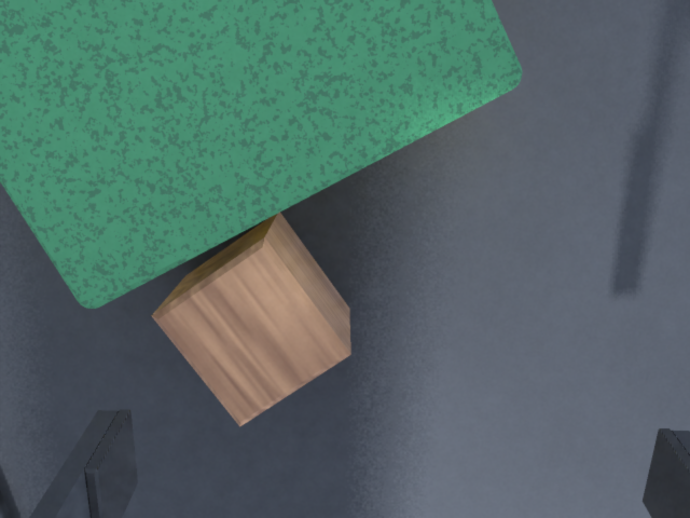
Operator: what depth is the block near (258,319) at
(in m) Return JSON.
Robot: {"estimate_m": 0.133}
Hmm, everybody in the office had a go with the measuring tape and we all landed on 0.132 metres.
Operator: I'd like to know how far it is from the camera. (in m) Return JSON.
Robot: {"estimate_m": 0.132}
